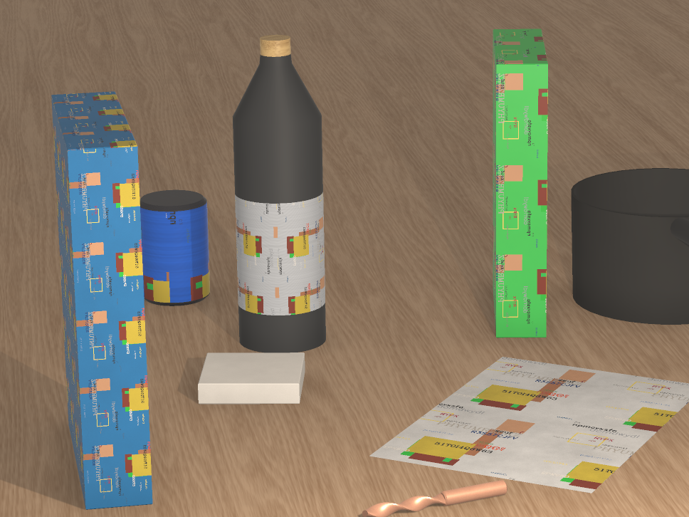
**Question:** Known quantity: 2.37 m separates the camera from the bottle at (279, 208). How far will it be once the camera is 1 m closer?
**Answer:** It works out to 1.37 m.

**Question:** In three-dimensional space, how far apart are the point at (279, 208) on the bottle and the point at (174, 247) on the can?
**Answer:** 0.21 m

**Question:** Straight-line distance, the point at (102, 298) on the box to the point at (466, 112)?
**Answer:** It comes to 1.49 m.

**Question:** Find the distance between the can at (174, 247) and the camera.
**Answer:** That's 2.55 m.

